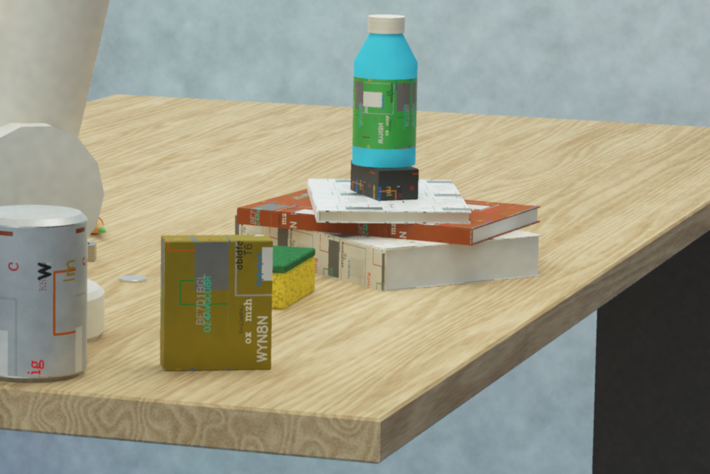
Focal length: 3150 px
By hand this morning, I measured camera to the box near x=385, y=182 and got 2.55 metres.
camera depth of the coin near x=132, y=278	2.49 metres
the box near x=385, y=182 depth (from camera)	2.55 metres
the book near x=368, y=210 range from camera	2.5 metres
